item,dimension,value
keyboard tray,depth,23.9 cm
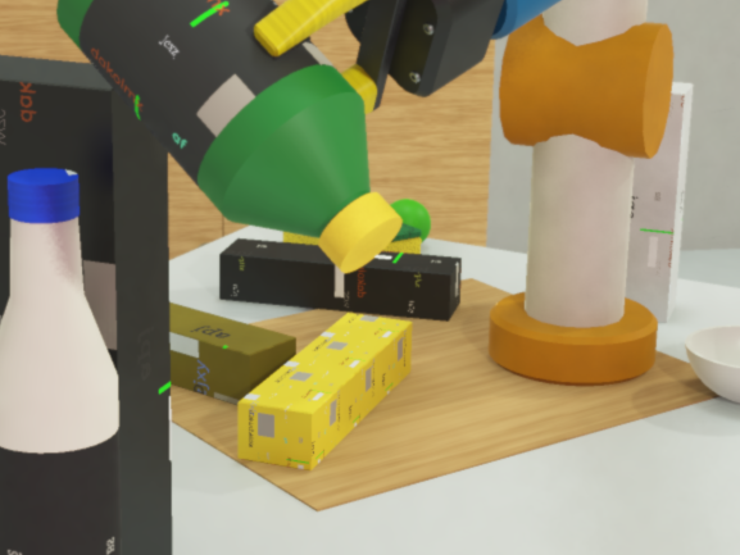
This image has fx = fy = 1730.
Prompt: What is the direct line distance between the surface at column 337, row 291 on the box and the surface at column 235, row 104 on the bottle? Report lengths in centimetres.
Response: 67.7 cm

